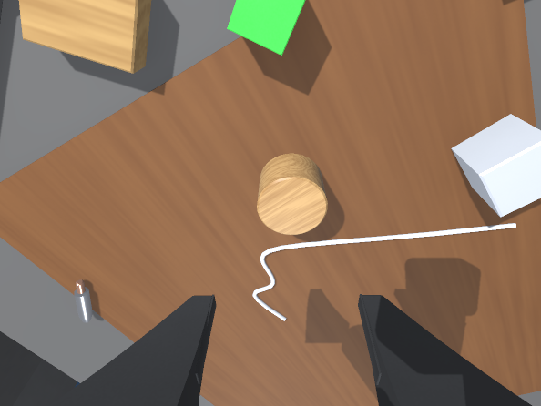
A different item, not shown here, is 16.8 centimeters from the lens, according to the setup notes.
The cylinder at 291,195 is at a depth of 16.8 centimeters.
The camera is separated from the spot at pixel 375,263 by 23.3 centimeters.
